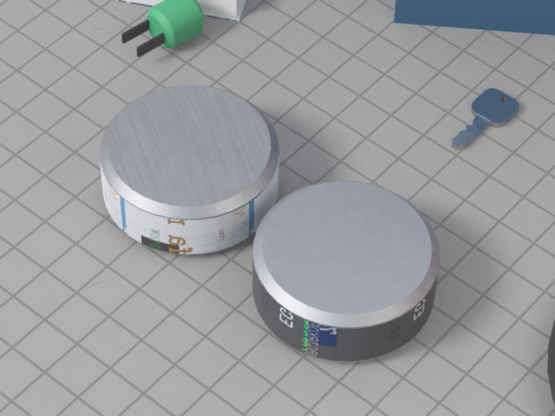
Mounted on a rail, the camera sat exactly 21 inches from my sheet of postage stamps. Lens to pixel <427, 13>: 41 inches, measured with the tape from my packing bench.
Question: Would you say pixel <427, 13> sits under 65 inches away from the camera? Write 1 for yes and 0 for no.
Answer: 1

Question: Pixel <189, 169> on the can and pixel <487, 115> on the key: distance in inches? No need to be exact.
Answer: Around 7 inches.

